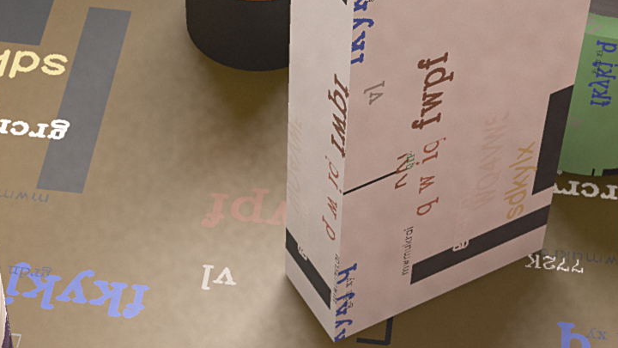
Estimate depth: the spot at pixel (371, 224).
about 60.2 centimetres

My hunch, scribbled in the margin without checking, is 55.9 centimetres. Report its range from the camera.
about 60.2 centimetres

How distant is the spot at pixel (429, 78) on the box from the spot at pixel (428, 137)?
about 2.8 centimetres

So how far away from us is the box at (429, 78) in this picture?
about 56.2 centimetres

